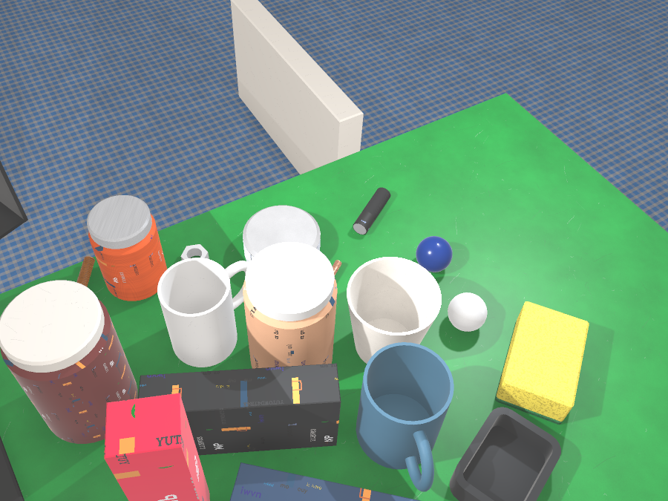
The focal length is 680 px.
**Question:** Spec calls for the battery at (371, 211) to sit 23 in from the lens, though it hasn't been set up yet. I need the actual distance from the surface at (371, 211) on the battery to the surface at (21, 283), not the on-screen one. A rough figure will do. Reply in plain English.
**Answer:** The distance from the surface at (371, 211) on the battery to the surface at (21, 283) is 56 in.

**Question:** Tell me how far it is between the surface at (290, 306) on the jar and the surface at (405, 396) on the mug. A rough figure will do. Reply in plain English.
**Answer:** A straight line from the surface at (290, 306) on the jar to the surface at (405, 396) on the mug would be 7 in long.

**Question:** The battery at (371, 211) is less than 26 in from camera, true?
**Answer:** nope

